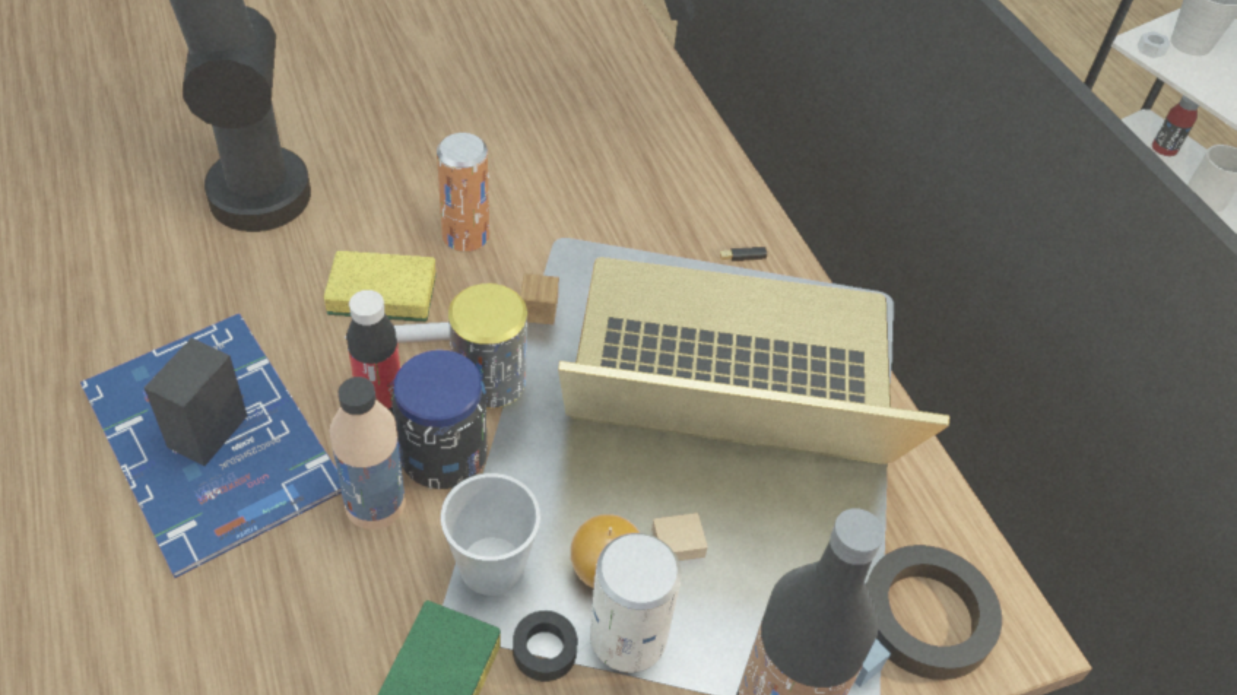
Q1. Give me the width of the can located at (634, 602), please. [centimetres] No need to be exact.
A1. 6 cm

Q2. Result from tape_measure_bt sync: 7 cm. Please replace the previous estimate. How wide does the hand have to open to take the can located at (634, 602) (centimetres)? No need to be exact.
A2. 7 cm

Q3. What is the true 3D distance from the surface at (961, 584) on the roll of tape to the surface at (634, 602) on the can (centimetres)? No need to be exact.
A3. 36 cm

